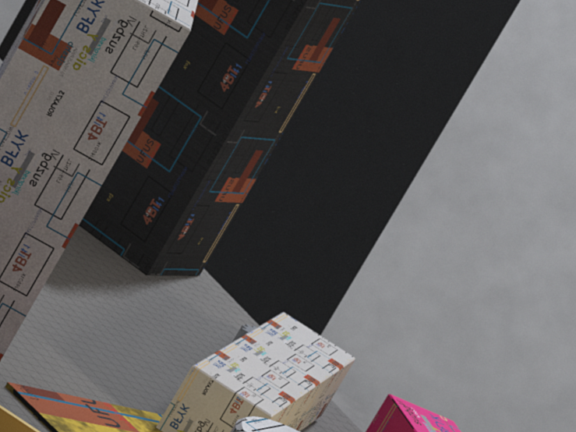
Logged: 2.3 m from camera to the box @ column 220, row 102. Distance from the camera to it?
2.3 m.
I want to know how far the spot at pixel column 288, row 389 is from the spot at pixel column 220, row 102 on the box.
Approx. 0.25 m.
